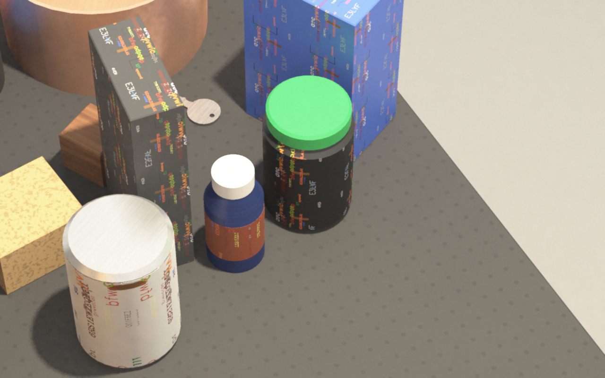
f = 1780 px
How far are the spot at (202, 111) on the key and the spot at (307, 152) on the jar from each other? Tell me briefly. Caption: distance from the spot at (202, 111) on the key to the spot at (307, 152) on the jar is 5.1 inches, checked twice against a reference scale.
Straight line: 5.1 inches.
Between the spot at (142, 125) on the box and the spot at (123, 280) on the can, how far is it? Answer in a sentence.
I get 3.2 inches.
